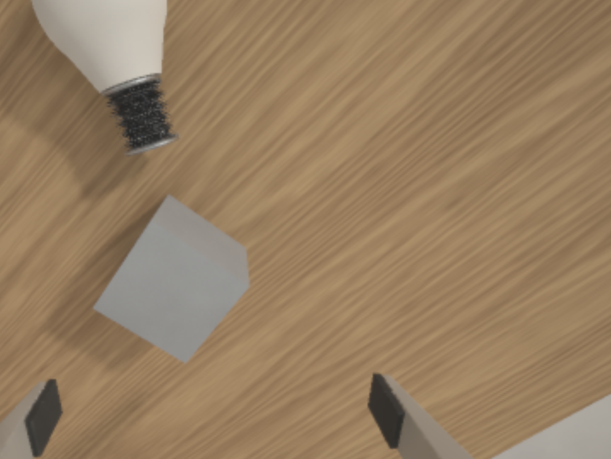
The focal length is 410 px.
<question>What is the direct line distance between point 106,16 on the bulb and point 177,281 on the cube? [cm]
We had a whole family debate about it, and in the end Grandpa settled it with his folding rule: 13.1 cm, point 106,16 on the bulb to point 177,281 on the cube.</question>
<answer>13.1</answer>
